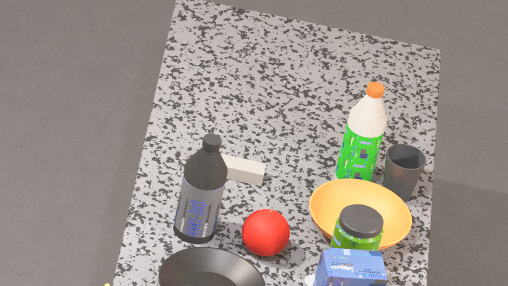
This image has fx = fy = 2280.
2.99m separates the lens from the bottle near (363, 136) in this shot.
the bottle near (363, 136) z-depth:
2.99m
